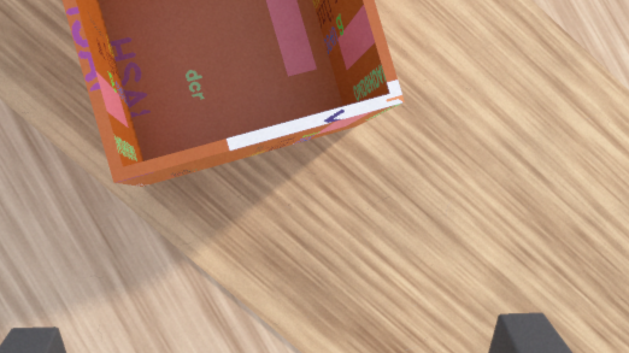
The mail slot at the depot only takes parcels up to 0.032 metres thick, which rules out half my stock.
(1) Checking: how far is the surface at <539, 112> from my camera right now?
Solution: 0.289 metres
